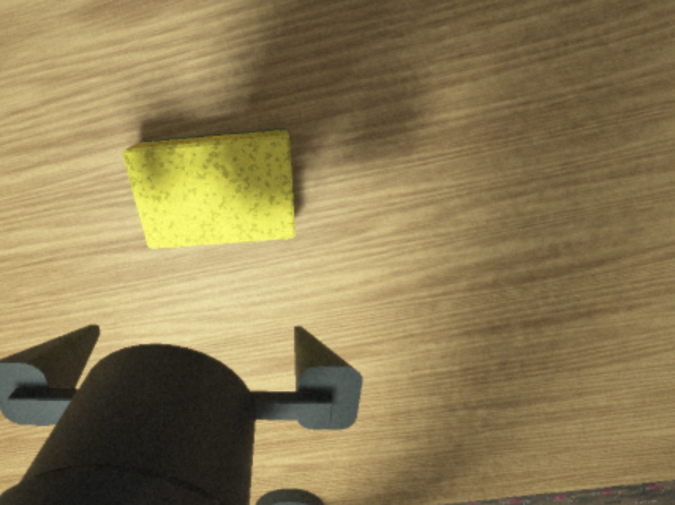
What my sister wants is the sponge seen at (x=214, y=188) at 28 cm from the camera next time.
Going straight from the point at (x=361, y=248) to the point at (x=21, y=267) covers 28.1 cm.
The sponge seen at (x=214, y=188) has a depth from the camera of 23.5 cm.
